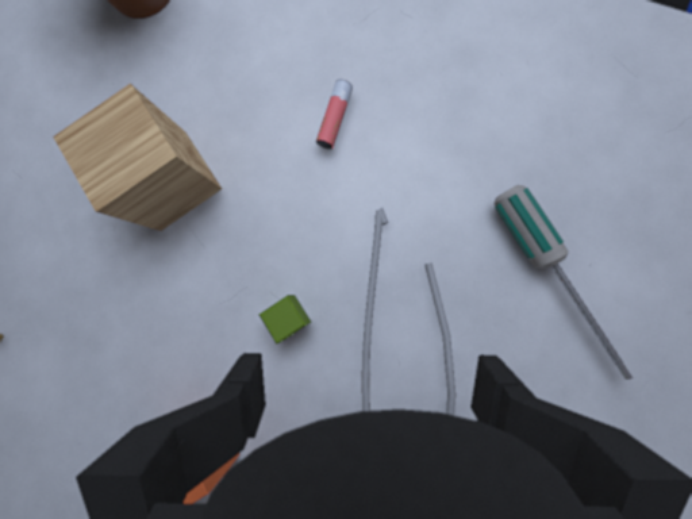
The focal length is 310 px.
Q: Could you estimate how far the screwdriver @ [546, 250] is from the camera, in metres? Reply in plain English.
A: 0.2 meters or so.
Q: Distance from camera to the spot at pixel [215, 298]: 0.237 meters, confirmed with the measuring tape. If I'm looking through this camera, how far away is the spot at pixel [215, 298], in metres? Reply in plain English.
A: Based on your figure, 0.237 meters.
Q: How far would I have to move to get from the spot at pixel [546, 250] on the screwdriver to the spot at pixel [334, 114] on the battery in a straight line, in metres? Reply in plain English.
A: It comes to 0.174 meters.
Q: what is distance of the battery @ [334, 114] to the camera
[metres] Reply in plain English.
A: It's 0.23 meters away.
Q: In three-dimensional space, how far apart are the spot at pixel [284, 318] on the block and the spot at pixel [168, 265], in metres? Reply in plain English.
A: Straight line: 0.11 meters.
